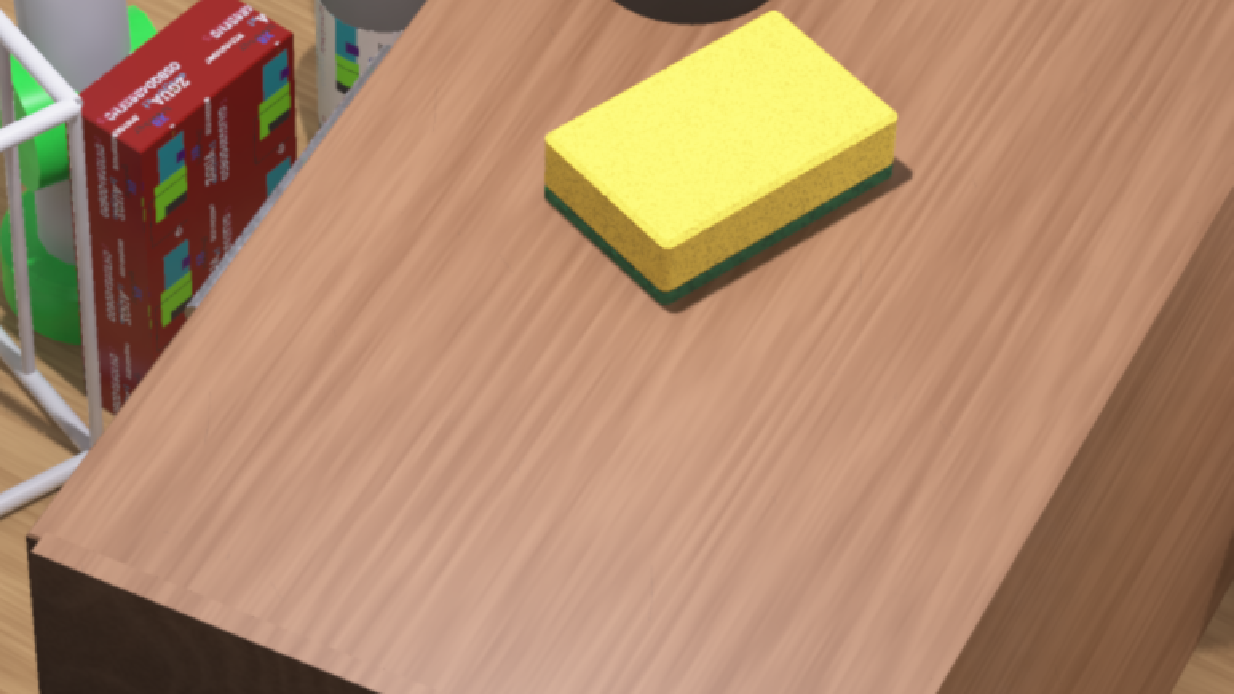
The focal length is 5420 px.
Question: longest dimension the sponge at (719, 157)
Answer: 0.11 meters.

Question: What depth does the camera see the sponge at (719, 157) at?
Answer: 1.87 meters.

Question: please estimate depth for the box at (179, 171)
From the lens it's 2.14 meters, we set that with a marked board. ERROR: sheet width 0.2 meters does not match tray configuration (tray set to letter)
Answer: 2.14 meters.

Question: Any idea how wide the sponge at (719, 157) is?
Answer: 0.07 meters.

